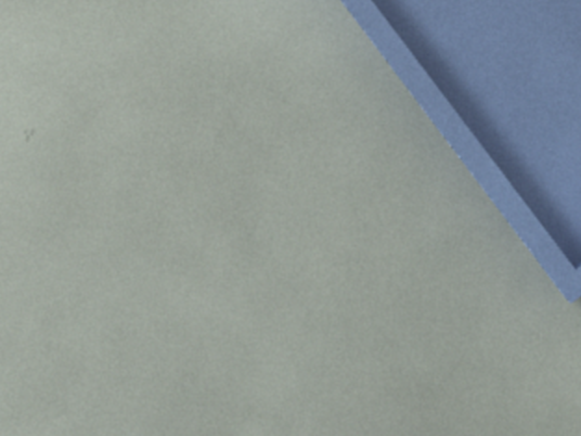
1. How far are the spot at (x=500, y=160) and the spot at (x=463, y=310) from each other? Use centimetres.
3.2 centimeters
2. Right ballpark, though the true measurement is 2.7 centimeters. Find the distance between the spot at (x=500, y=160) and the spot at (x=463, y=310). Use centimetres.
2.7 centimeters
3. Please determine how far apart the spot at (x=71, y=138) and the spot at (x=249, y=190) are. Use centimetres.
3.4 centimeters
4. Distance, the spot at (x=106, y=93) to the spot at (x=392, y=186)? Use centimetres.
5.5 centimeters
